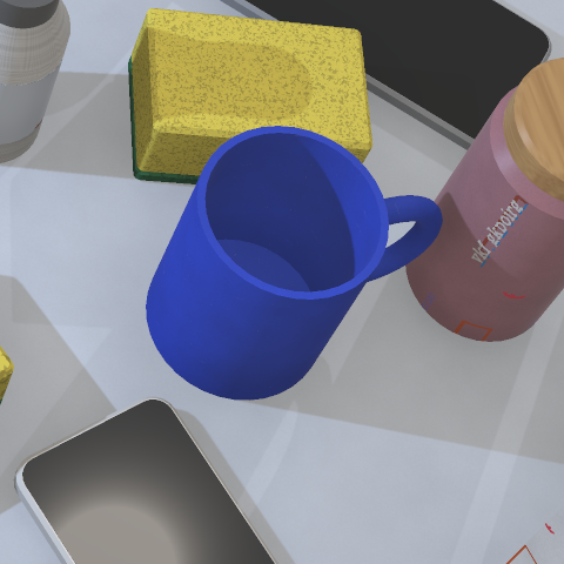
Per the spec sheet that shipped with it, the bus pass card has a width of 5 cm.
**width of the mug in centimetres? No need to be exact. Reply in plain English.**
Around 7 cm across.

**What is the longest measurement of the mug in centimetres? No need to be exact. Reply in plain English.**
I'd put the mug at 11 cm.

